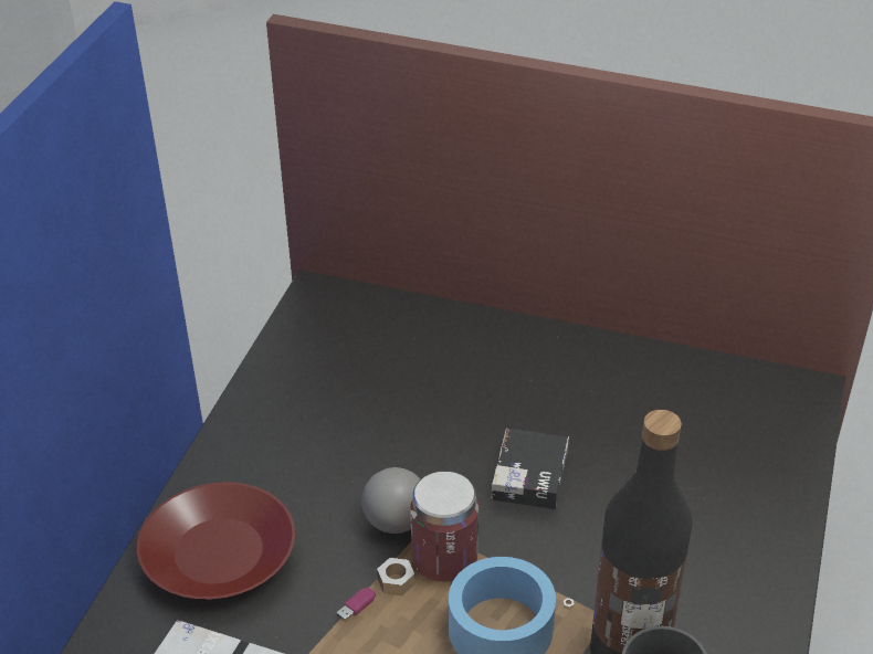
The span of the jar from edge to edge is 6.3 cm.
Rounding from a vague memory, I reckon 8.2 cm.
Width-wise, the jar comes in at 6.3 cm.
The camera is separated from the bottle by 117.4 cm.
